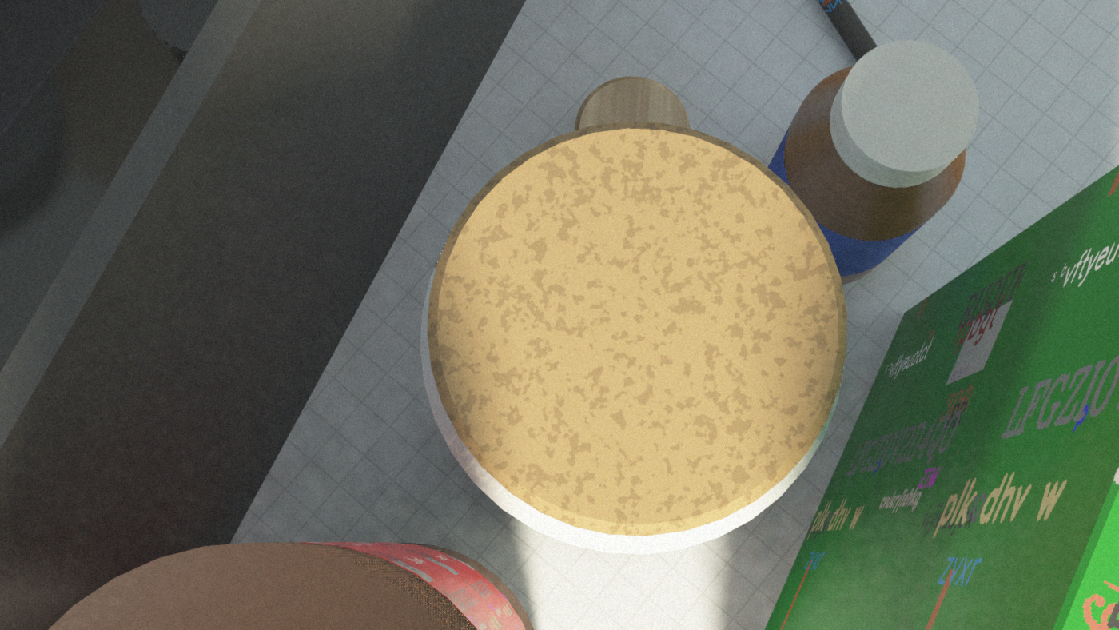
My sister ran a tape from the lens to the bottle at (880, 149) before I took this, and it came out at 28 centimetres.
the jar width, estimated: 7 centimetres.
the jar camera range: 23 centimetres.
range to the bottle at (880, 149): 28 centimetres.
